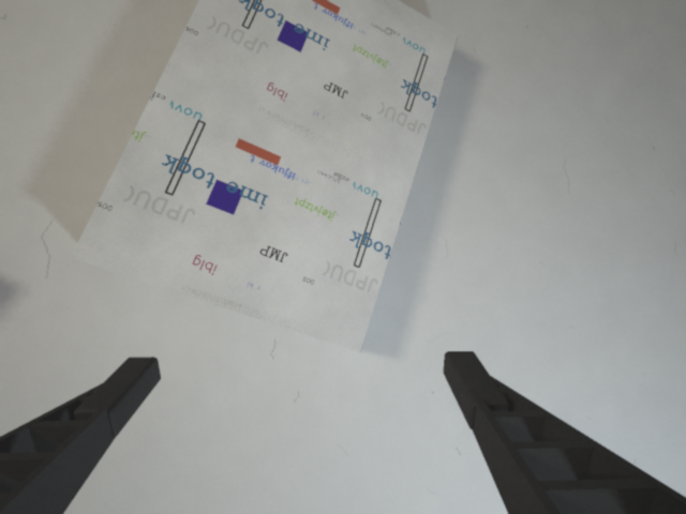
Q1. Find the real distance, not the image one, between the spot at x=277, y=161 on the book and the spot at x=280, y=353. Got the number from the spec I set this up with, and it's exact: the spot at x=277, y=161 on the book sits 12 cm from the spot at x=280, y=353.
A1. Based on your figure, 12 cm.

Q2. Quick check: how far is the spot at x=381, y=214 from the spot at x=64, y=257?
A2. It comes to 18.5 cm.

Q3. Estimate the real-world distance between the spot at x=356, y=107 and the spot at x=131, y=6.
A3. I get 15.5 cm.

